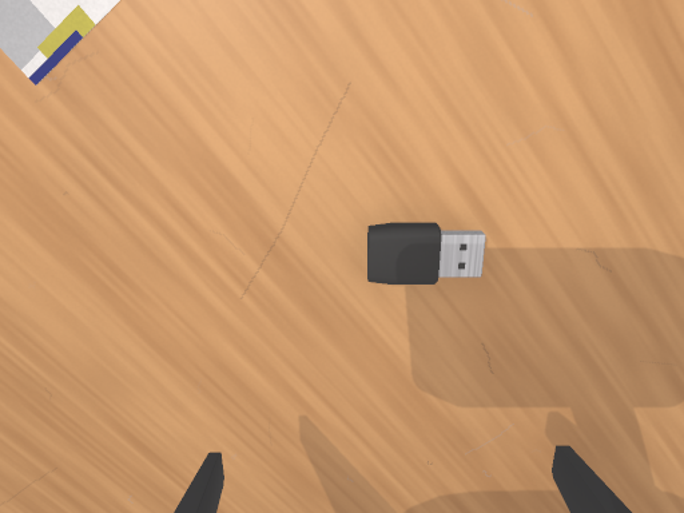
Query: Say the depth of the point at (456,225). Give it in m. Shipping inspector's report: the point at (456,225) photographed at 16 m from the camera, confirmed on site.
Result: I think there's been a mix-up: it looks like 0.128 m, not 16 m.
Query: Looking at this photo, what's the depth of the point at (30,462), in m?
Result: 0.156 m
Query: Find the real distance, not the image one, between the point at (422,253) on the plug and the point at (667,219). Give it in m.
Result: 0.068 m
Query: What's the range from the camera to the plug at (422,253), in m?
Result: 0.122 m
